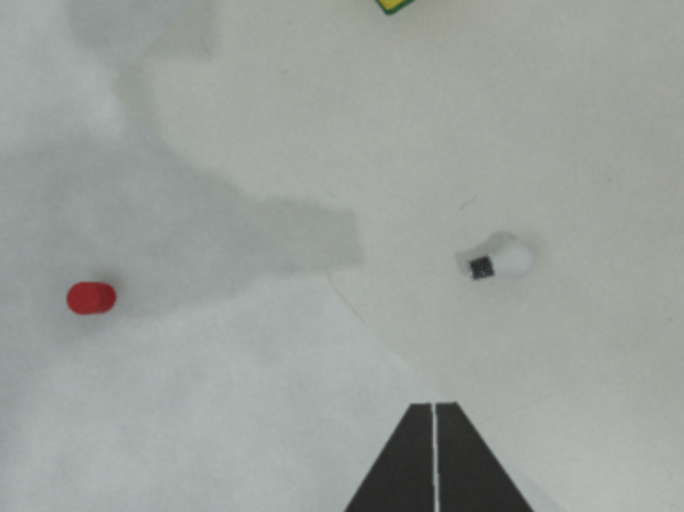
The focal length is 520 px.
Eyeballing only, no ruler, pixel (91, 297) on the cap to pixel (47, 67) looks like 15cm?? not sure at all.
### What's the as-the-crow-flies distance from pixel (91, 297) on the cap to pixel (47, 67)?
Roughly 12.6cm.

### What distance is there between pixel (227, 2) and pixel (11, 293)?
Roughly 18.6cm.

